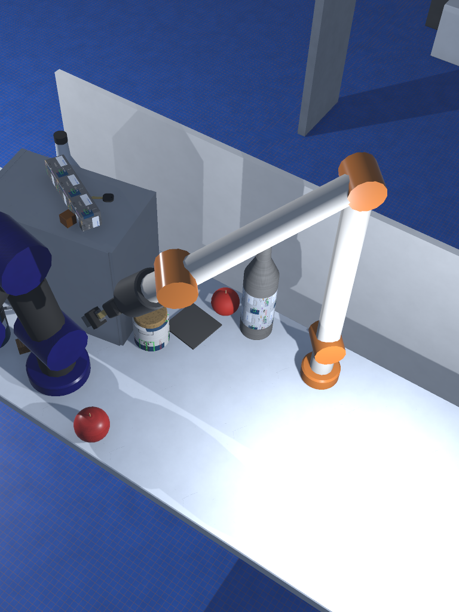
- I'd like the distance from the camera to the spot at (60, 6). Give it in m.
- 3.99 m
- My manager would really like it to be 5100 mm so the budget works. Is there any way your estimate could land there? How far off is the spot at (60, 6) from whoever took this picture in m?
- 3.99 m
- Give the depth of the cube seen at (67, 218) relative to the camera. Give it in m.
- 1.48 m
